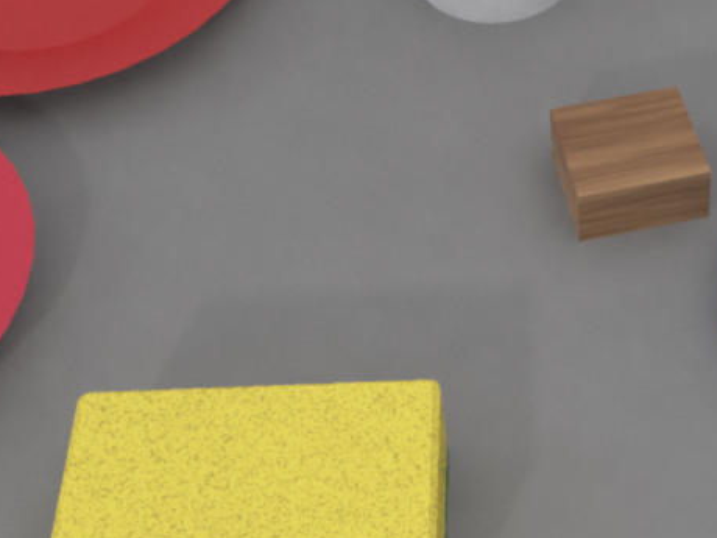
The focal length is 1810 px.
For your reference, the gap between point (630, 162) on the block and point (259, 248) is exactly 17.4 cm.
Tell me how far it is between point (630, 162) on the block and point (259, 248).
No need to estimate: it's 17.4 cm.
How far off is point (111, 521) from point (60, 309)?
16.1 cm
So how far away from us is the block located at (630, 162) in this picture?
Depth: 81 cm.
